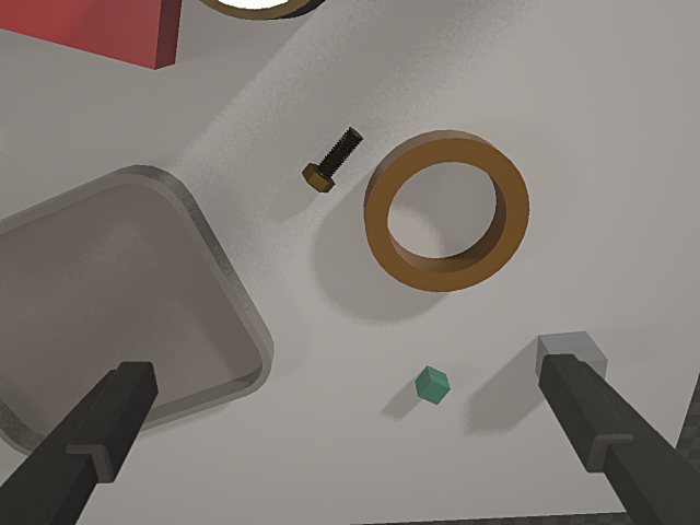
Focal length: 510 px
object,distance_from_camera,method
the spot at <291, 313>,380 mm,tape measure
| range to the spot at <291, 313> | 380 mm. |
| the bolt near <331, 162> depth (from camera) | 317 mm. |
